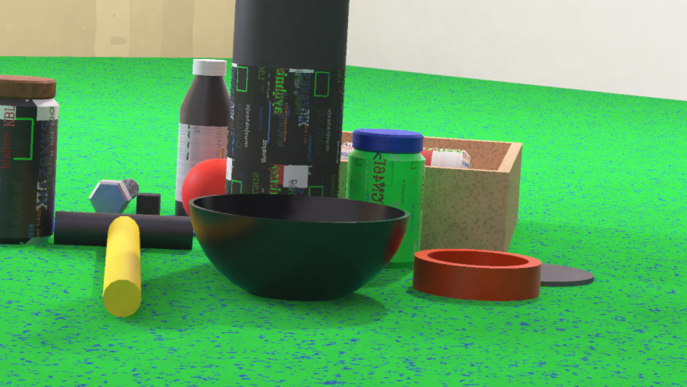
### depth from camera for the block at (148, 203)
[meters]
Maybe 1.84 metres.

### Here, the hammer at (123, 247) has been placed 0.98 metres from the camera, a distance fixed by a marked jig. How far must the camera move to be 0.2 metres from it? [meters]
It works out to 0.78 metres.

